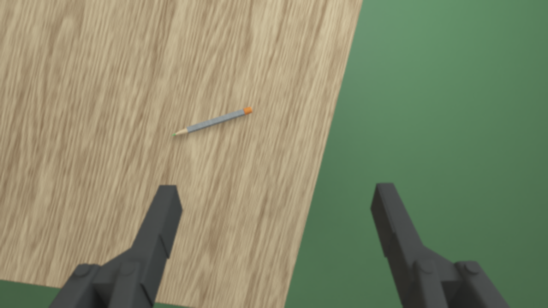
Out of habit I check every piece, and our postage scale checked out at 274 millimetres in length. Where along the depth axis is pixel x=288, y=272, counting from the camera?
About 464 millimetres
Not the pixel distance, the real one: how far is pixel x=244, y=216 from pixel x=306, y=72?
About 209 millimetres
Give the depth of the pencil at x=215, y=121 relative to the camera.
About 423 millimetres
